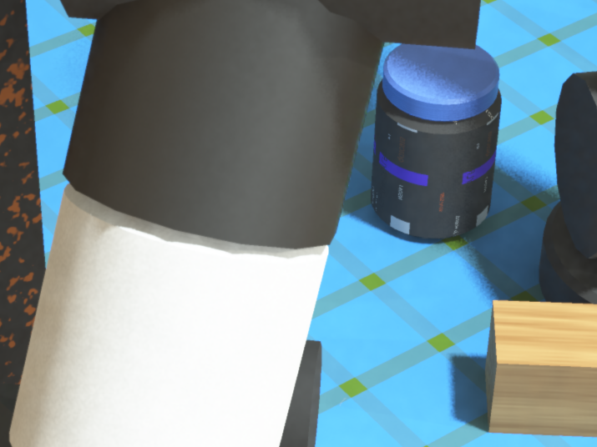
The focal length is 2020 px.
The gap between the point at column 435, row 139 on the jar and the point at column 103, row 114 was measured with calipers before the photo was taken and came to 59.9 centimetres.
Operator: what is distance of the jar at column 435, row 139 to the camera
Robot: ~88.8 centimetres
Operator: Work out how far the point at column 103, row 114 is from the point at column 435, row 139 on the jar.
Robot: 59.9 centimetres
